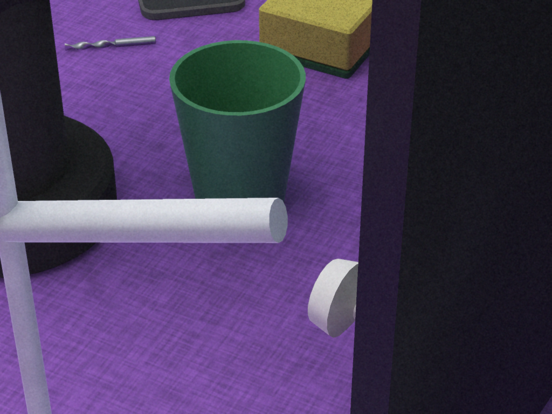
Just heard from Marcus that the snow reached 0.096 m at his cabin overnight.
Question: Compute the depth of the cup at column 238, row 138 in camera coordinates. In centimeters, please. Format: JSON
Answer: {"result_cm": 69.5}

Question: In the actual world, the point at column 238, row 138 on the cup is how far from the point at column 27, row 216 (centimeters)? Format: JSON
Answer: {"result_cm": 29.5}

